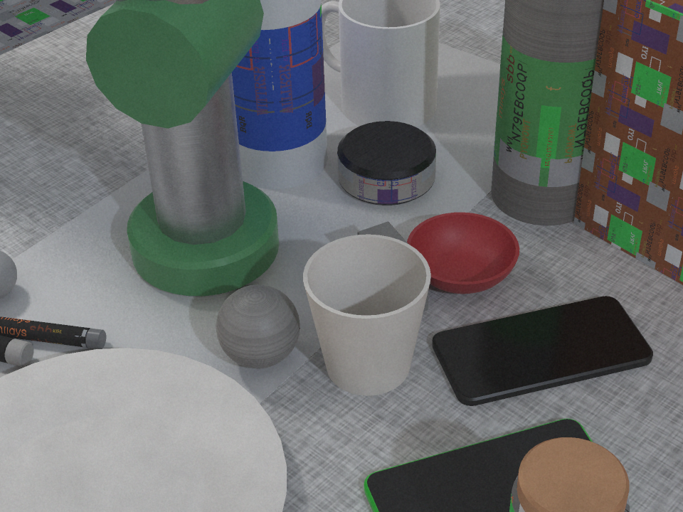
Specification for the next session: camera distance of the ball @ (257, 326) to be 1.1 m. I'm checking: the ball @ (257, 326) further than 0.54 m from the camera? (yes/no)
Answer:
Yes
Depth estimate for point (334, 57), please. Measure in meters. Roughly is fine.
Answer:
~1.09 m
